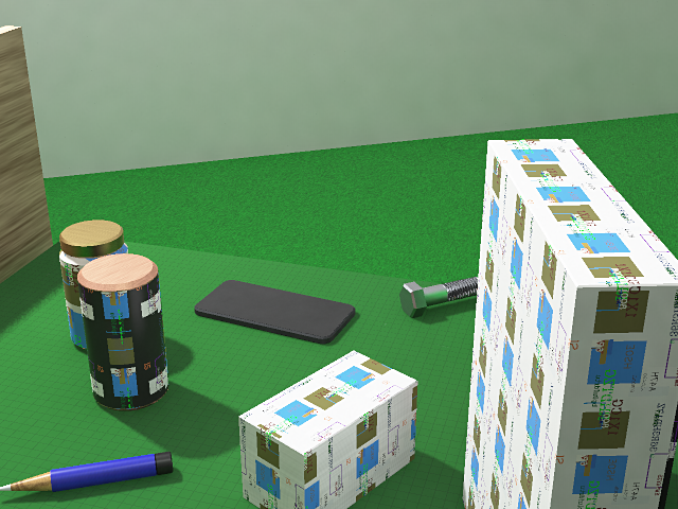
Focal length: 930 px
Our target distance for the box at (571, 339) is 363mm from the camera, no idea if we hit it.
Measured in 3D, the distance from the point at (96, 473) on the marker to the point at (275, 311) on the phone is 289mm.
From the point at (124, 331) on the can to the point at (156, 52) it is 2452mm.
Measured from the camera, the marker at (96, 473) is 698mm away.
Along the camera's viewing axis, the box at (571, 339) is 406mm out.
